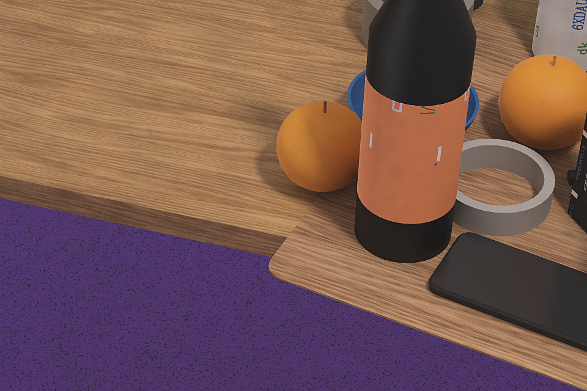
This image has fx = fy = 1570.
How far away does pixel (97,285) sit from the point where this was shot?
Depth: 2.41 metres.
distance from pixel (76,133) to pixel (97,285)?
Around 1.13 metres, point to point.
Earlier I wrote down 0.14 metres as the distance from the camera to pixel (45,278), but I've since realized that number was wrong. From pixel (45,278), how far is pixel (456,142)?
1.39 metres or so.
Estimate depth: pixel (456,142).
Roughly 1.14 metres.
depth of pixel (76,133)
About 1.31 metres.
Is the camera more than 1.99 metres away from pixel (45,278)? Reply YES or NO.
YES.
